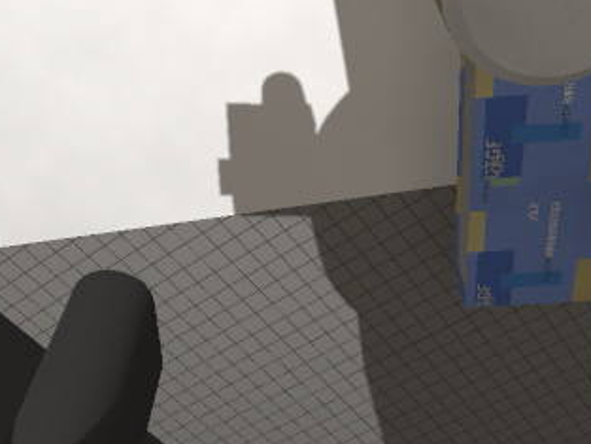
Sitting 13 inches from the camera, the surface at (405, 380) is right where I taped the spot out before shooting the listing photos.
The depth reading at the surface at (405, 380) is 13 inches.
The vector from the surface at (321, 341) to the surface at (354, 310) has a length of 0.9 inches.
